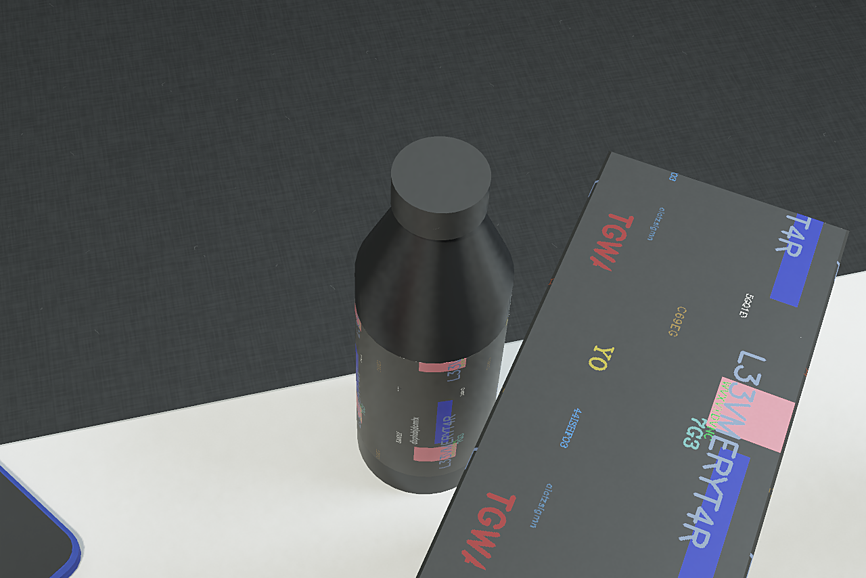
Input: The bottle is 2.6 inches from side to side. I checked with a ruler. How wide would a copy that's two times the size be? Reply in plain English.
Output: Going by the figure you gave, it's 5.2 inches.
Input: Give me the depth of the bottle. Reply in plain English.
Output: Depth: 21.4 inches.
